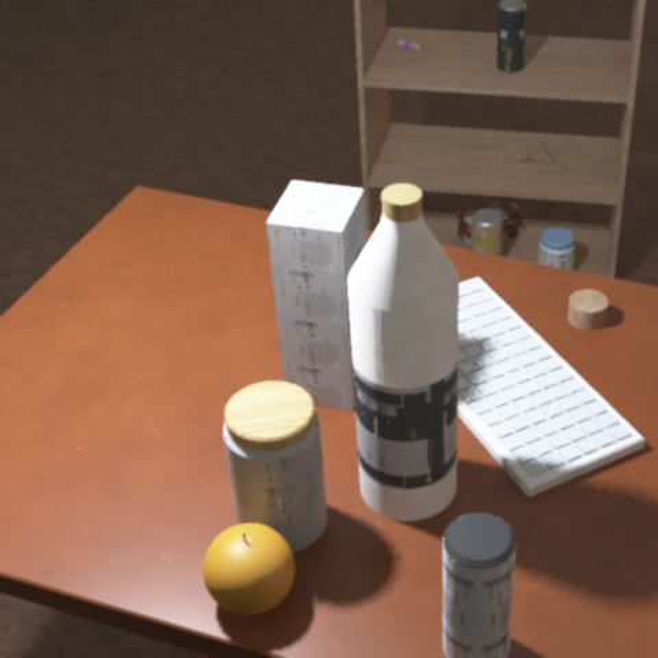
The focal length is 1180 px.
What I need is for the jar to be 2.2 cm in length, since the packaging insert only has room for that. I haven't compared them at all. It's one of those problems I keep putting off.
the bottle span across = 8.4 cm.
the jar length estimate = 12.9 cm.
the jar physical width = 7.6 cm.
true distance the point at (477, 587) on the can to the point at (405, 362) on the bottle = 18.8 cm.
